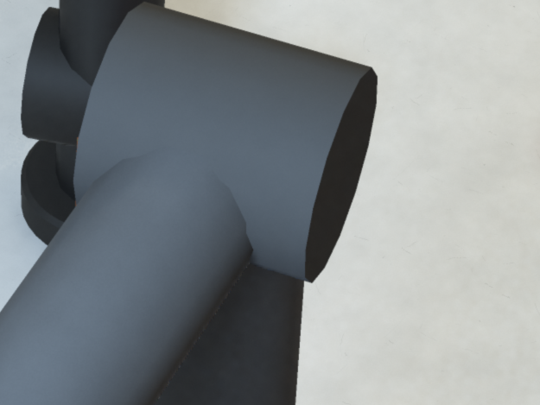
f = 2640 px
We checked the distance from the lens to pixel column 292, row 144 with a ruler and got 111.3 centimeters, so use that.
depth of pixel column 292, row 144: 111.3 centimeters
